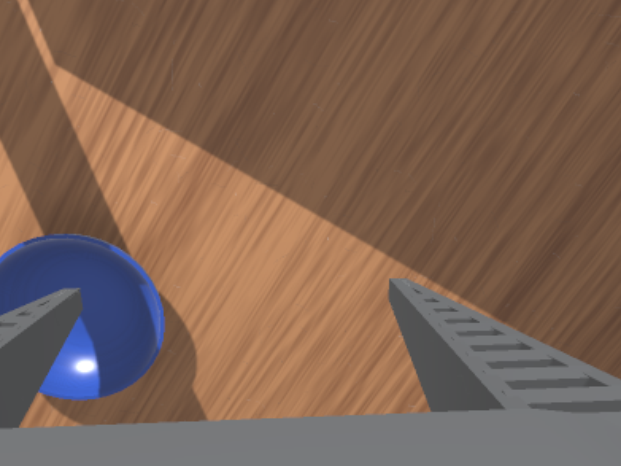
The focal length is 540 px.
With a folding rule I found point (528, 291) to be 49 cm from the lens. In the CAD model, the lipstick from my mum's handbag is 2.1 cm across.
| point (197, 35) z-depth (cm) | 40 |
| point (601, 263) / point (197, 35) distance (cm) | 39 |
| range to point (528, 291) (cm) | 49 |
